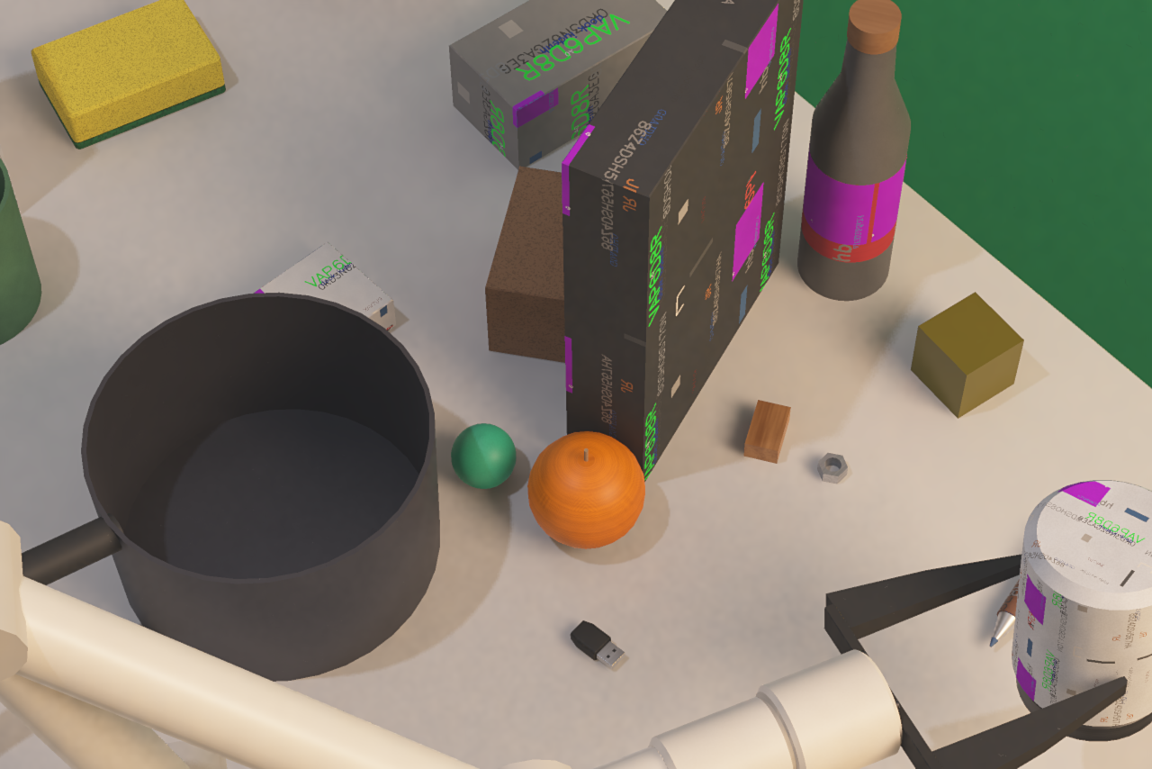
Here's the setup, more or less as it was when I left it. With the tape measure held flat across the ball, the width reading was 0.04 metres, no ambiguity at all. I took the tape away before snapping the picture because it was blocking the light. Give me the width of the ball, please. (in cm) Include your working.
Physical size ≈ 4.0 cm (your figure)
There's nothing to calculate: the width is 4.0 cm.
